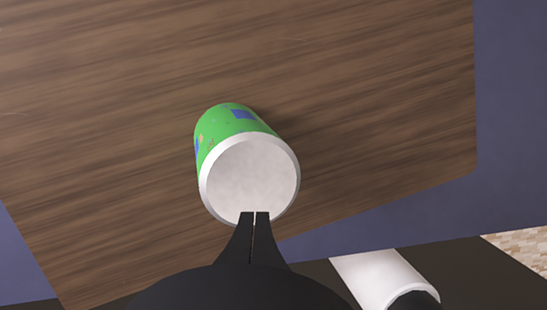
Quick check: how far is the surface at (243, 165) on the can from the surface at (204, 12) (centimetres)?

about 15.6 centimeters

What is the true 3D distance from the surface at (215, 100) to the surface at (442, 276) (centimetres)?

about 88.1 centimeters

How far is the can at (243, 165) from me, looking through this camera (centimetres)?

about 21.4 centimeters

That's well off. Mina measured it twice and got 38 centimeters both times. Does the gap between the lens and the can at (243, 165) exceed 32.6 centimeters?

yes

